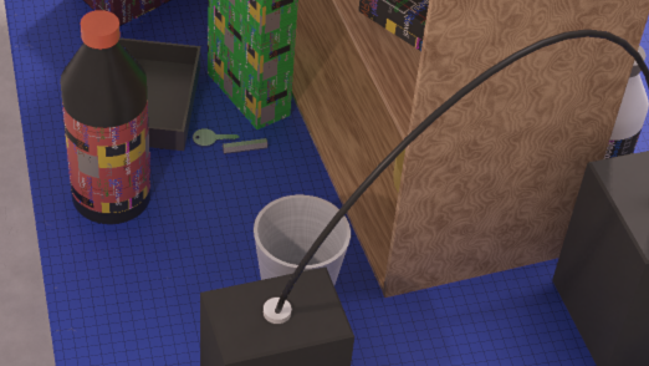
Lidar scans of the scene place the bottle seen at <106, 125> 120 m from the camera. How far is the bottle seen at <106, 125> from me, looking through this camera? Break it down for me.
120 m can't be right, so I'll go by the picture.
Real size ≈ 6.7 cm
Endpoints: (64, 119), (147, 114)
Size in the image = √((147 - 64)² + (119 - 114)²) = 83 px
Focal length ≈ 1490 px
Distance = focal length × real size / size in the image = 1490 × 6.7 / 83 = 120.3 cm
